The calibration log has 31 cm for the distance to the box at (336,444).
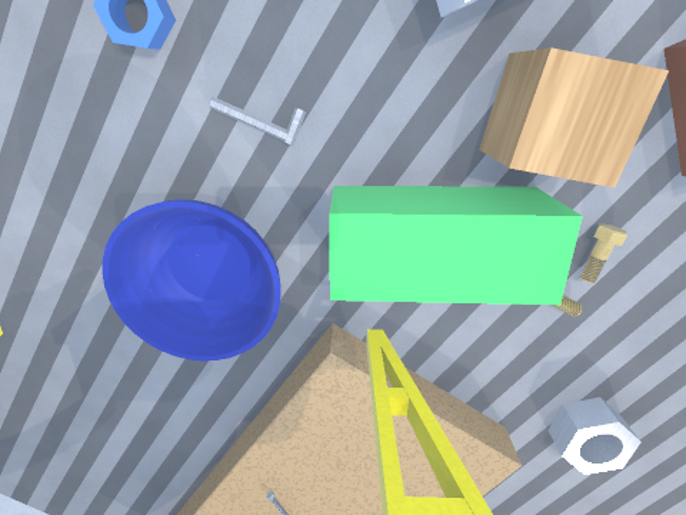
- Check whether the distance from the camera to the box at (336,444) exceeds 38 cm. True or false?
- False
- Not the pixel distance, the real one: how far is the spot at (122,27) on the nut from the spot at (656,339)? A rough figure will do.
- 41 cm
